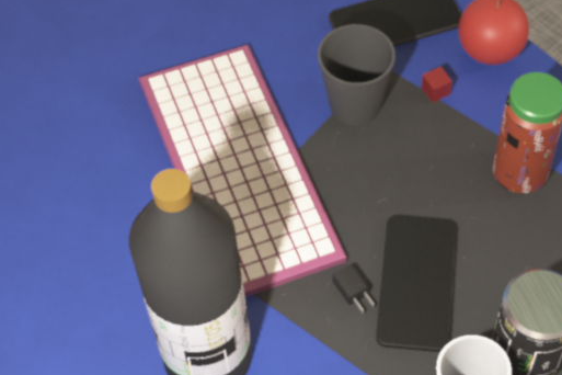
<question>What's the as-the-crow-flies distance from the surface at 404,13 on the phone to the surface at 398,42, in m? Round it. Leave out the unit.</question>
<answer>0.04</answer>
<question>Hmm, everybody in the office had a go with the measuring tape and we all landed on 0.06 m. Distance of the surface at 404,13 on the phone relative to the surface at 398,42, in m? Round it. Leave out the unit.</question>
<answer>0.06</answer>
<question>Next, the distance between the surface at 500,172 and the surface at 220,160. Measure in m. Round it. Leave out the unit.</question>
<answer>0.42</answer>
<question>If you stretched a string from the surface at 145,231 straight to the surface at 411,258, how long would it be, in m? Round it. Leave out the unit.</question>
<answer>0.51</answer>
